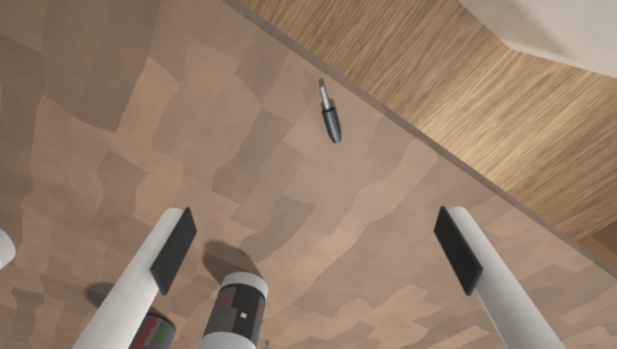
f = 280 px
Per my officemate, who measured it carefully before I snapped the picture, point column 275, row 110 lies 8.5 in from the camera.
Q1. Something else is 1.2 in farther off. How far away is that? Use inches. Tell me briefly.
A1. That comes to 9.7 in.

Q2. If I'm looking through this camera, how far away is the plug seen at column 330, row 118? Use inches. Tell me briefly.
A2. The camera is 8.1 in from the plug seen at column 330, row 118.

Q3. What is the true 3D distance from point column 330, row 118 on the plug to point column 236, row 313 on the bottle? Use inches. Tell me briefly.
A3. It comes to 8.3 in.

